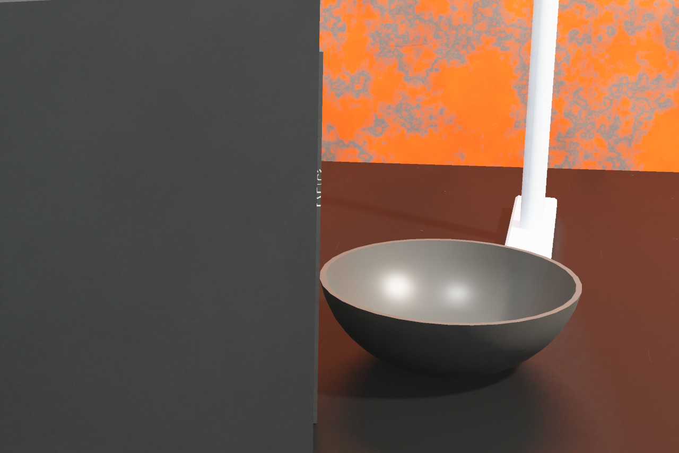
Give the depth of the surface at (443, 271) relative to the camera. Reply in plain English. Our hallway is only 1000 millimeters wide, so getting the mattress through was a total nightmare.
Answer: 734 millimeters, roughly.
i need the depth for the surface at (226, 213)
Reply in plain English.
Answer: Roughly 383 millimeters.
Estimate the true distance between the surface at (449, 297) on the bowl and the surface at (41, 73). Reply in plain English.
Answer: Close to 417 millimeters.
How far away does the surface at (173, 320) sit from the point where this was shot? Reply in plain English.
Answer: Close to 383 millimeters.
